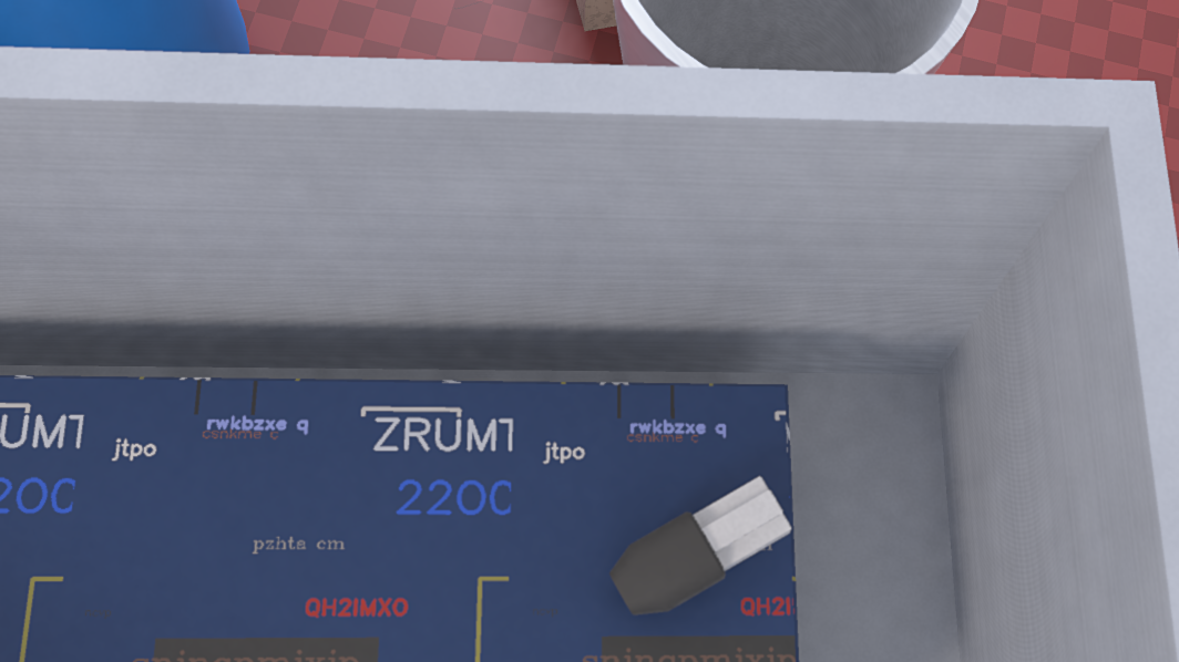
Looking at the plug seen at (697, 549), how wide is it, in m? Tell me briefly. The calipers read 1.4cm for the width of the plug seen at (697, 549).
0.014 meters
